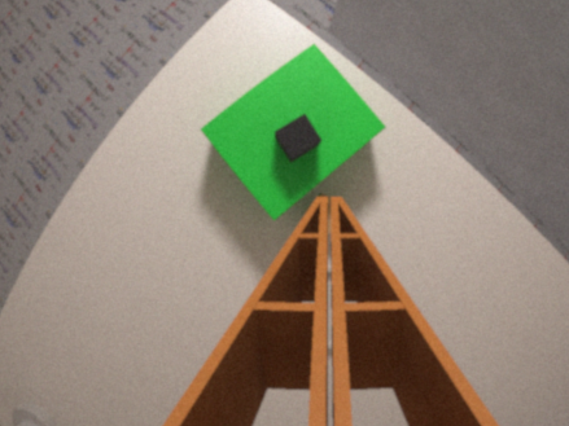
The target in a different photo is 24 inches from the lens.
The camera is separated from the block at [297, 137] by 13 inches.
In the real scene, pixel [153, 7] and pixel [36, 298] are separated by 41 inches, point to point.
